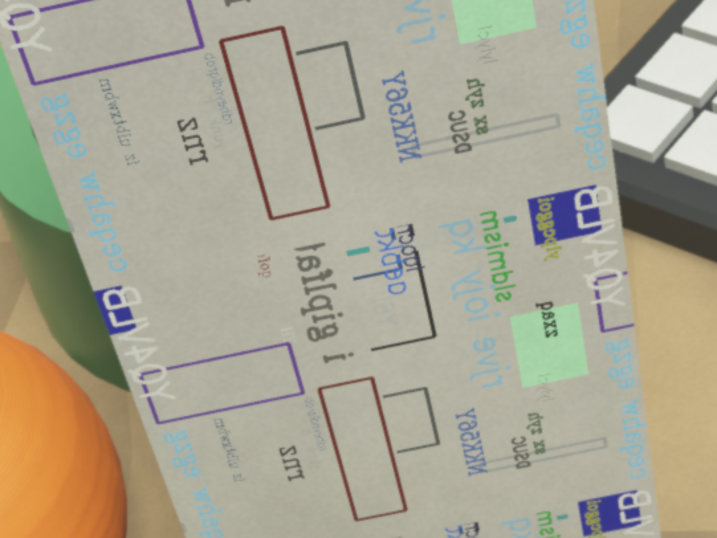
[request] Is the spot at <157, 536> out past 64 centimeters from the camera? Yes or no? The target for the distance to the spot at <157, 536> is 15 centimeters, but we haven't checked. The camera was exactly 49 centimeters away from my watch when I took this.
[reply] no
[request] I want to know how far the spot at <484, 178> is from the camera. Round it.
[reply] 27 centimeters
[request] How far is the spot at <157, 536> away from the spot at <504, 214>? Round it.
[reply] 18 centimeters
